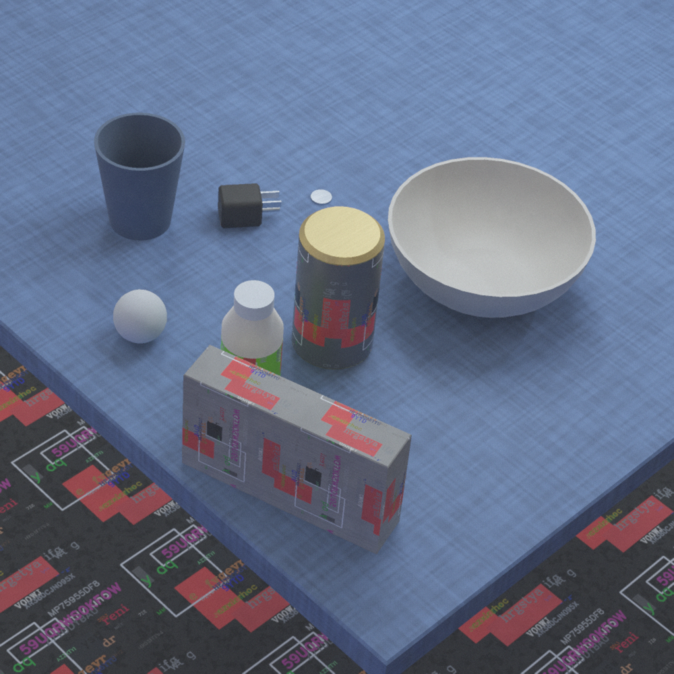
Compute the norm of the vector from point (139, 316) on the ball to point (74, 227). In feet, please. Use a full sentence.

The straight-line distance between point (139, 316) on the ball and point (74, 227) is 0.5 ft.

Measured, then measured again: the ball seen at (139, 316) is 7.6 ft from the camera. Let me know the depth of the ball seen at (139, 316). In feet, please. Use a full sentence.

Along the camera's viewing axis, the ball seen at (139, 316) is 7.6 ft out.

